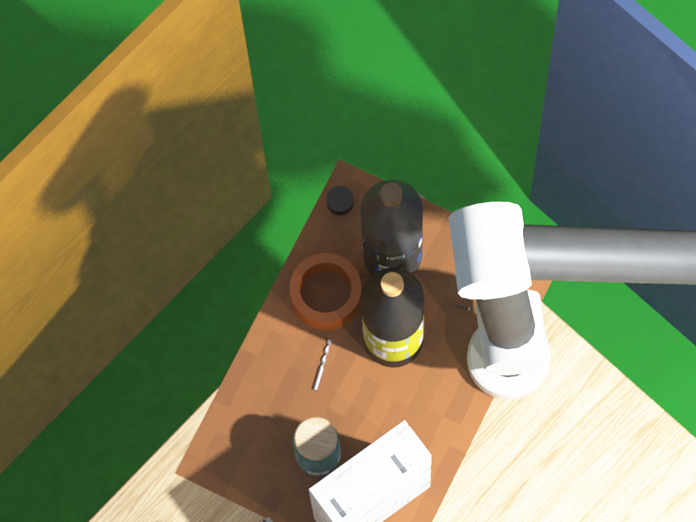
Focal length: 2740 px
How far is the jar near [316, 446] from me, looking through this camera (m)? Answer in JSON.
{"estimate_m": 3.87}

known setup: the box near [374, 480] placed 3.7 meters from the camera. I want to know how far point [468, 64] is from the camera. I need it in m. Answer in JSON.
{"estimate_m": 5.02}

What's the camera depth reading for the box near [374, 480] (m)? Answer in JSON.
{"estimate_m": 3.7}

